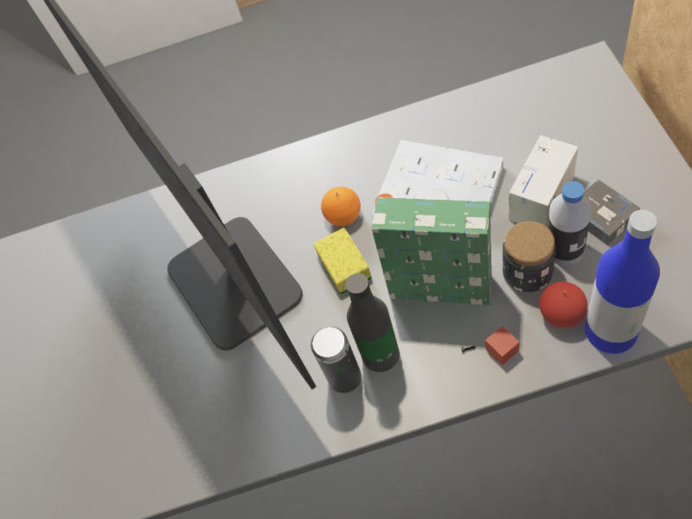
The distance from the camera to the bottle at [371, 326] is 104.6 cm.
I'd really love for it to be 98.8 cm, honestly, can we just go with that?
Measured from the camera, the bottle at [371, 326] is 104.6 cm away.
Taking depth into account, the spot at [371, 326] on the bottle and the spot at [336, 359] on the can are 6.8 cm apart.
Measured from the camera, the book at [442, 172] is 130.9 cm away.
